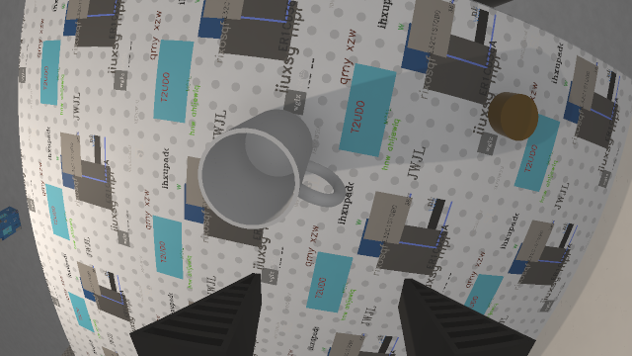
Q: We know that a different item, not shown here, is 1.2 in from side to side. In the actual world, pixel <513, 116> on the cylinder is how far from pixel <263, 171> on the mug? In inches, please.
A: 10 in
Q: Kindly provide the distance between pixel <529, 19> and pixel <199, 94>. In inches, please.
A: 54.8 in
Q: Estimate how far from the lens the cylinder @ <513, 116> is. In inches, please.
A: 10.3 in
